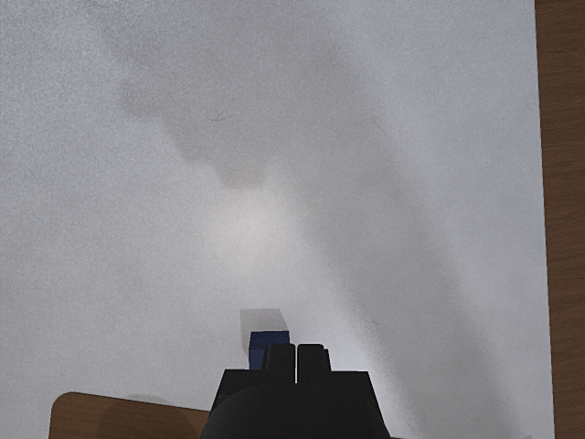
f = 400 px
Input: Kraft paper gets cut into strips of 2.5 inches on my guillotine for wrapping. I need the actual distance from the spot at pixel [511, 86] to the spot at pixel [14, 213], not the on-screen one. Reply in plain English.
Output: Roughly 12.5 inches.
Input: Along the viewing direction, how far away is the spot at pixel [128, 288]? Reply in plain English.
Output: Somewhere near 10.3 inches.
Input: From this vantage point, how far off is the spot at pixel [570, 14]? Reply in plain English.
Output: Around 41.4 inches.
